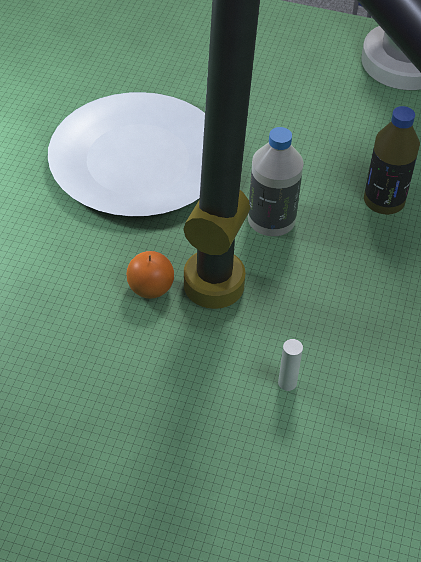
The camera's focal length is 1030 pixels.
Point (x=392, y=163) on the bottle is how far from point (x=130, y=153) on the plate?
0.39 m.
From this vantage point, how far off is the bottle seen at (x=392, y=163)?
1.41 m.
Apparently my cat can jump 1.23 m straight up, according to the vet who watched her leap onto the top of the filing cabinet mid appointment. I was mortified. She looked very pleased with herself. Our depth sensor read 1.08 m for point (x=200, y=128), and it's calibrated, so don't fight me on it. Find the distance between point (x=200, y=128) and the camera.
1.08 m.
